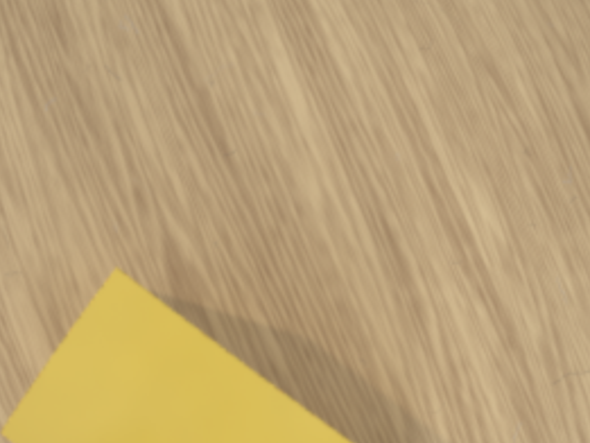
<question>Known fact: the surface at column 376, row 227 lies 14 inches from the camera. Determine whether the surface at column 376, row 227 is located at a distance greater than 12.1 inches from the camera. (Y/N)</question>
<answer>Y.</answer>
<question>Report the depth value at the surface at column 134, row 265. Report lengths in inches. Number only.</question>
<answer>13.3</answer>
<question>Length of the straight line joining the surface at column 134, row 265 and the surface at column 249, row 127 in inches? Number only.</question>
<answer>3.8</answer>
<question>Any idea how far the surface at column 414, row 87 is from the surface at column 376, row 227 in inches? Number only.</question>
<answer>3.4</answer>
